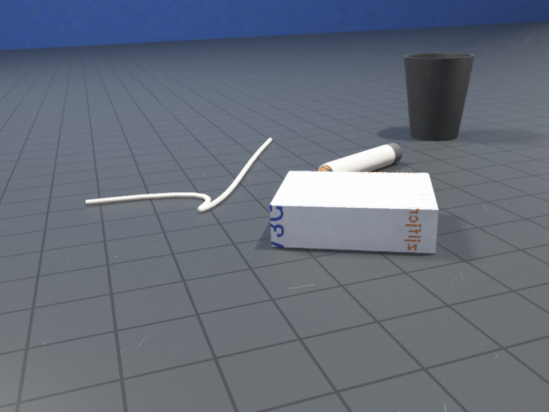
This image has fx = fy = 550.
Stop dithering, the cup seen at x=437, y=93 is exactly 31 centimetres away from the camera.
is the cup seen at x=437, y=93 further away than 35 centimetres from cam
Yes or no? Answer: no
